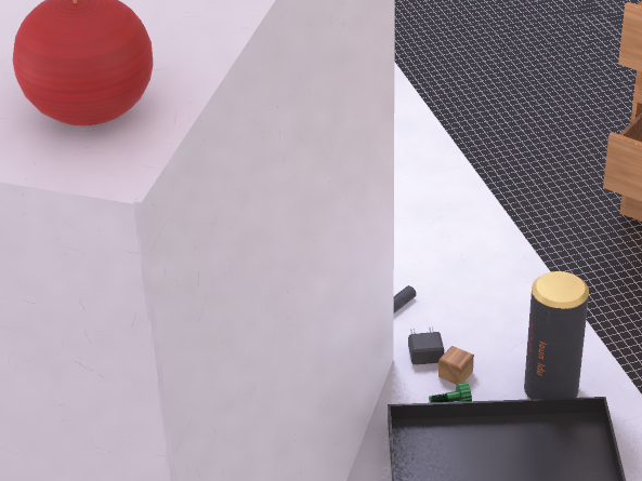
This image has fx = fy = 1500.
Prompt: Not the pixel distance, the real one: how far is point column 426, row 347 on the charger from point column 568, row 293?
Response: 179 mm

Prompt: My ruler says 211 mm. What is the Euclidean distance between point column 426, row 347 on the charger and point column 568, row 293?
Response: 211 mm

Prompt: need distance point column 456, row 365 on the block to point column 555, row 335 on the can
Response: 141 mm

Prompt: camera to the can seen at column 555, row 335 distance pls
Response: 1635 mm

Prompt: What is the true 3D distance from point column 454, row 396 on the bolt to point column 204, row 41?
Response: 750 mm

